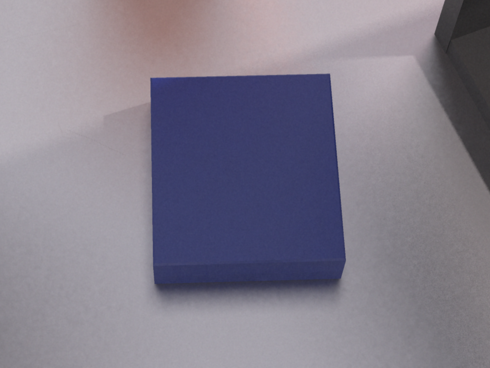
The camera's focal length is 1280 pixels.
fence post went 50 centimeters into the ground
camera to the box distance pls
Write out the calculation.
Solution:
Real size: about 7.8 cm
Endpoints: (152, 180), (338, 175)
Apparent size = sqrt((338 - 152)^2 + (180 - 175)^2) = 186 px
Depth = focal length * real size / apparent size = 1280 * 7.8 / 186 = 53.7 cm
